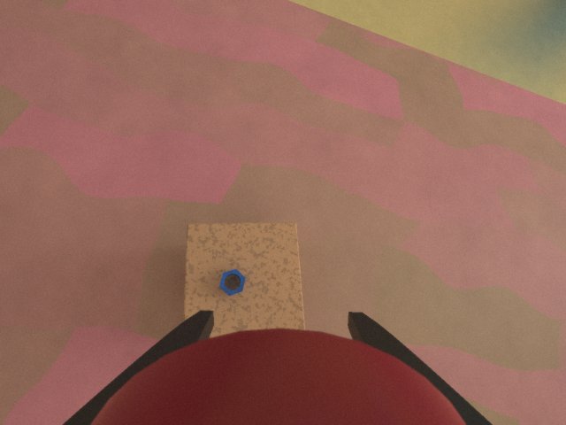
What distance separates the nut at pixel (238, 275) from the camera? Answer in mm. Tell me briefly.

The depth of the nut at pixel (238, 275) is 155 mm.

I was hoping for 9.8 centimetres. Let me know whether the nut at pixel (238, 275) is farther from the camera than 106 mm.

Yes

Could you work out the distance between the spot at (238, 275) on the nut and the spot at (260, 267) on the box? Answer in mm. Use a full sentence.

From the spot at (238, 275) on the nut to the spot at (260, 267) on the box it is 16 mm.

